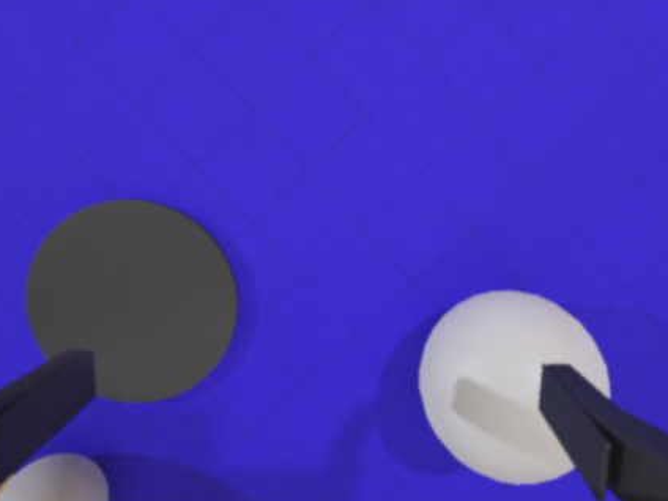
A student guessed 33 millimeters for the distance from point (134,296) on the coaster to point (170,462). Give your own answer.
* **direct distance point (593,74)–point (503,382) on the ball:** 131 millimeters
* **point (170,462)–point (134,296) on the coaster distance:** 78 millimeters
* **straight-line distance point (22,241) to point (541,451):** 215 millimeters
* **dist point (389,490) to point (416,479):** 13 millimeters
